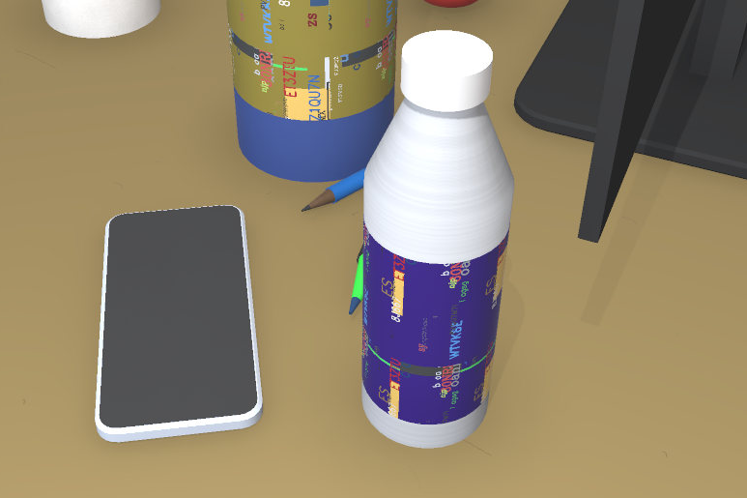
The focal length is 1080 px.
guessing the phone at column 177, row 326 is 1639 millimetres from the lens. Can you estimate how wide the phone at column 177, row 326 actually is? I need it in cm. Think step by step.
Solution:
Depth ≈ 48.6 cm
Edge pixels: (99, 329), (253, 314)
Span in pixels = √((253 − 99)² + (329 − 314)²) = 155 px
Actual span = depth × span in pixels / focal length = 48.6 × 155 / 1080 = 7.0 cm
